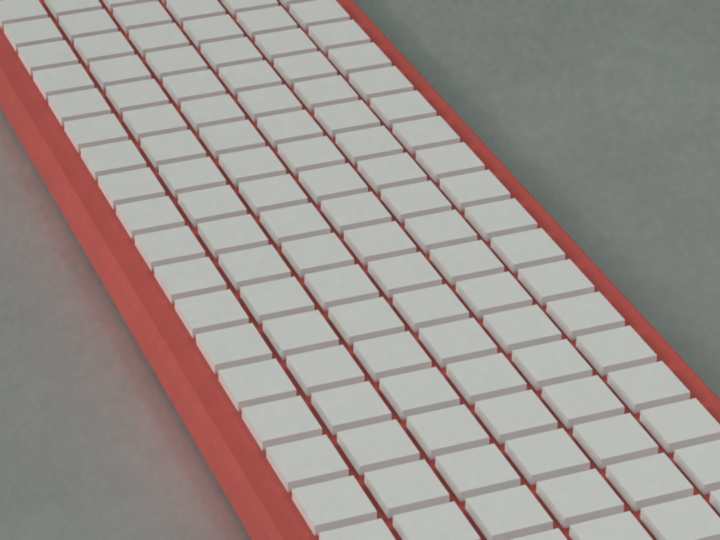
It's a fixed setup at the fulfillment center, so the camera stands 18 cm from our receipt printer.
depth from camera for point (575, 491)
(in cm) ~60.7cm
